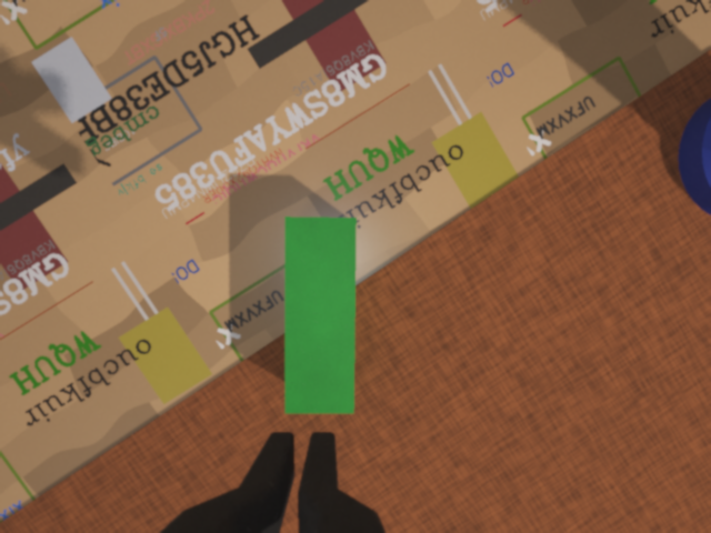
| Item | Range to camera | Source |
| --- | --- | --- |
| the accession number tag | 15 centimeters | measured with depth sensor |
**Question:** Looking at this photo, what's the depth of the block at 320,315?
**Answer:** 21.5 centimeters.

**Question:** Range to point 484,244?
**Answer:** That's 25.6 centimeters.

